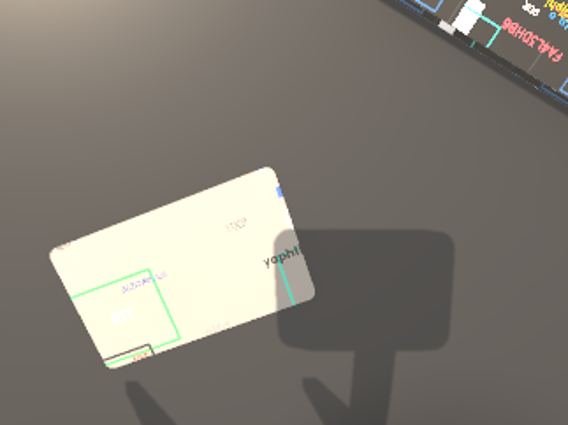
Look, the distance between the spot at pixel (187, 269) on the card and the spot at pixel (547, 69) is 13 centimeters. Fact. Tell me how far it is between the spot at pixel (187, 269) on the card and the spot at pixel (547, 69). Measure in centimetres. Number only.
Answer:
13
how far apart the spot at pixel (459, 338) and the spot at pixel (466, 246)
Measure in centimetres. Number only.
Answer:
3.8
